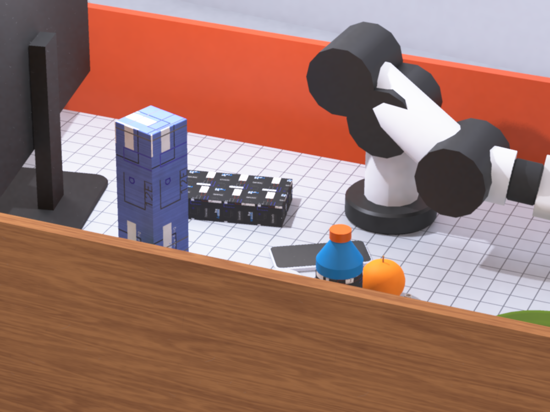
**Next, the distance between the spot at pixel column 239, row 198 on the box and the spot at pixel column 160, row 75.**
From the spot at pixel column 239, row 198 on the box to the spot at pixel column 160, row 75 it is 1.5 feet.

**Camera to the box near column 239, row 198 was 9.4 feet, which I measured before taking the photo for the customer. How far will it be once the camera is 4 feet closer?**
That comes to 5.4 feet.

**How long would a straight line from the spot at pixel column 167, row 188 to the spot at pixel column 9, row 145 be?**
Taking depth into account, the spot at pixel column 167, row 188 and the spot at pixel column 9, row 145 are 0.8 feet apart.

